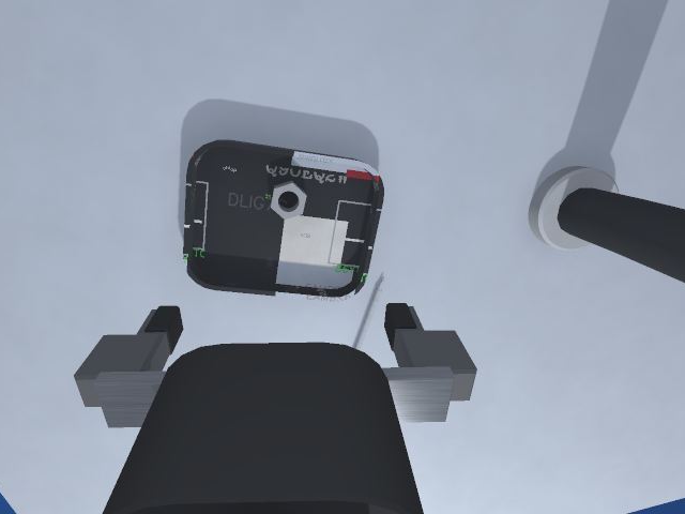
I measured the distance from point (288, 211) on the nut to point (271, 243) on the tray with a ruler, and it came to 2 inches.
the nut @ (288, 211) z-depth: 16.9 inches
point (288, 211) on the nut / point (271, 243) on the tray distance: 2 inches
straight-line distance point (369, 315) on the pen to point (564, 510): 22.1 inches
